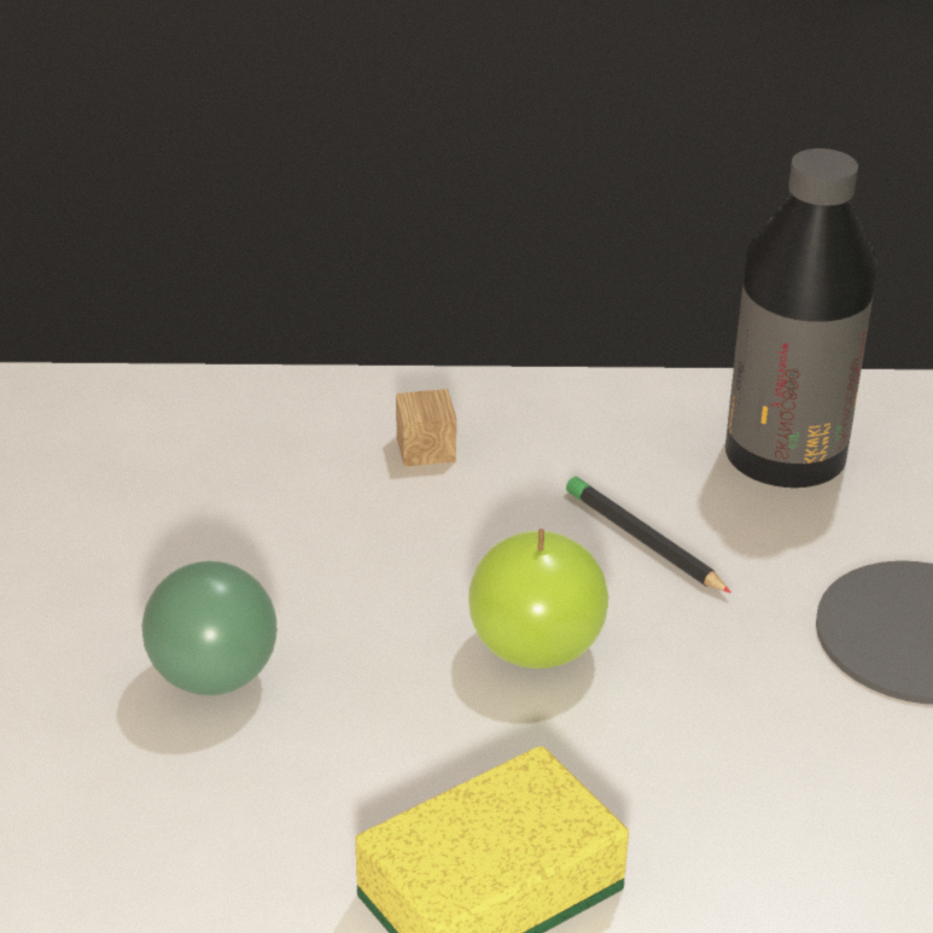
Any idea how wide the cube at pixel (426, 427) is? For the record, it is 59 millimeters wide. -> 59 millimeters
